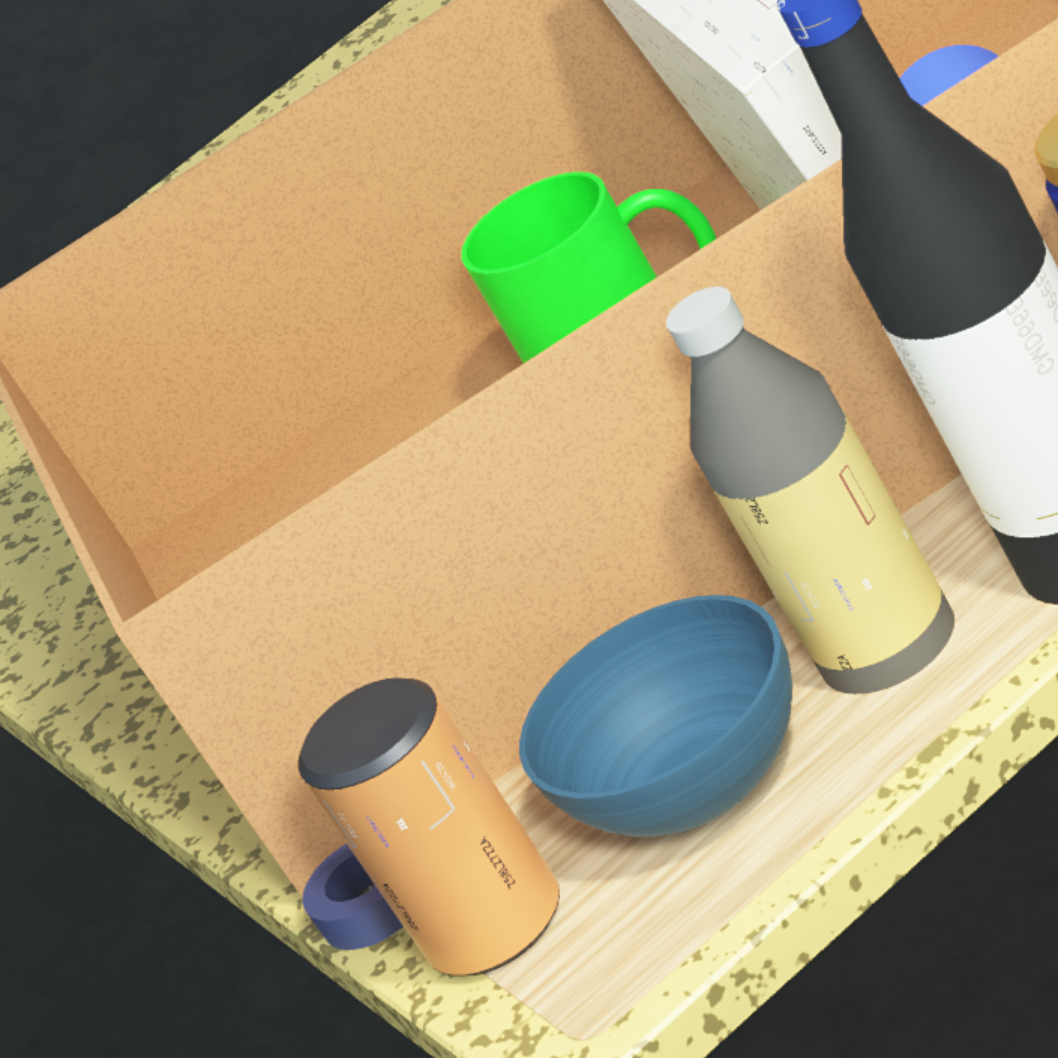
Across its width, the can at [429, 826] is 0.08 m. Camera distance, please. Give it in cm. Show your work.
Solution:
True size ≈ 8.0 cm (given)
Endpoints: (366, 869), (494, 784)
Size in pixels = √((494 - 366)² + (869 - 784)²) = 154 px
Focal length ≈ 3850 px
Depth = focal length × true size / size in pixels = 3850 × 8.0 / 154 = 200.0 cm
